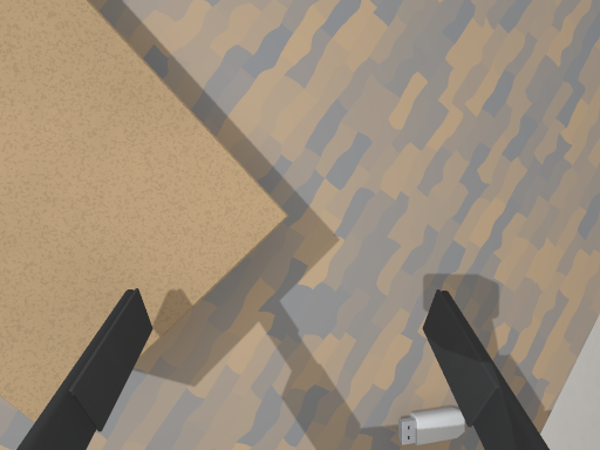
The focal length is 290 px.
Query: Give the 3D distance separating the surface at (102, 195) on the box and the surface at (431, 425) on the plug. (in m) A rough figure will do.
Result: Approximately 0.22m
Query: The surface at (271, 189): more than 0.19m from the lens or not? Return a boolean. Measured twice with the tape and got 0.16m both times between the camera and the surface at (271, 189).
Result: False
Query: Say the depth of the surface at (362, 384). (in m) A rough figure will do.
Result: Approximately 0.17m
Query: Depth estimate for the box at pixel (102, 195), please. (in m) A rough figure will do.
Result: Approximately 0.1m
